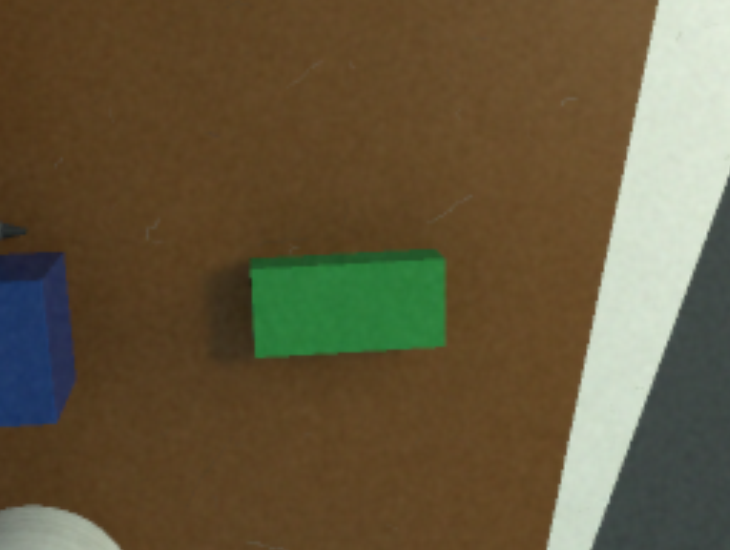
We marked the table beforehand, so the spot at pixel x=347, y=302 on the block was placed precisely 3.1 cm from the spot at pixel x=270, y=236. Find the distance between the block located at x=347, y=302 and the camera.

about 30.7 cm

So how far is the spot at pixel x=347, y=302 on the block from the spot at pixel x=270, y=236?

3.1 cm

